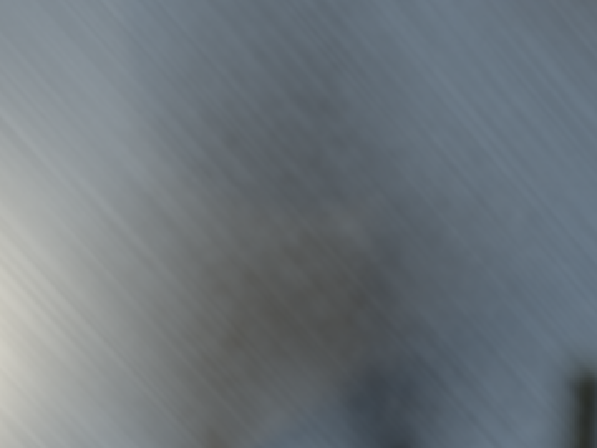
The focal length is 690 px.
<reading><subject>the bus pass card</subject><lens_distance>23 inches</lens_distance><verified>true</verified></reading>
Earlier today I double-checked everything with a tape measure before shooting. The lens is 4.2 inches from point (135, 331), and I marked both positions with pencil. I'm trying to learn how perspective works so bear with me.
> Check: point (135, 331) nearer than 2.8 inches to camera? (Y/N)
N
